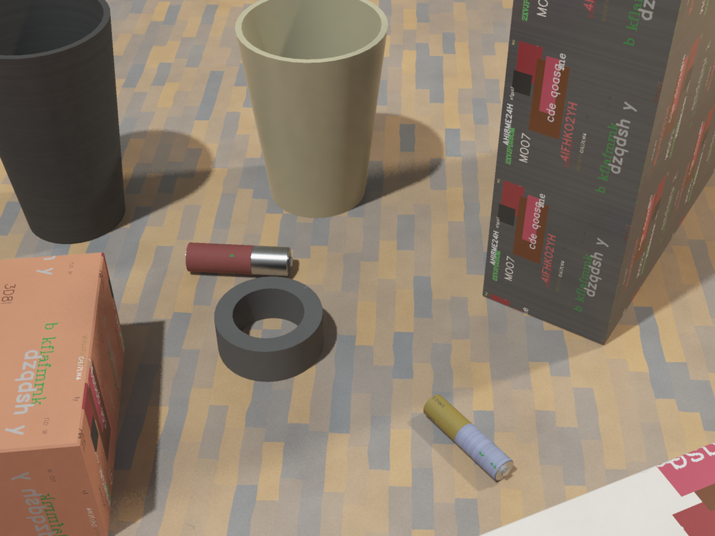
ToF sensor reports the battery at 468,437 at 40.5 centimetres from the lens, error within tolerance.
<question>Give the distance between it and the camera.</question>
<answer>40.5 centimetres, as you mentioned.</answer>
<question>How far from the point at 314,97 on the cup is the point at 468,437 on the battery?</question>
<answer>17.4 centimetres</answer>
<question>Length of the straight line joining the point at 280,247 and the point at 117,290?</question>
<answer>It comes to 8.2 centimetres.</answer>
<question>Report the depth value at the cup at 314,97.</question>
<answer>Depth: 46.9 centimetres.</answer>
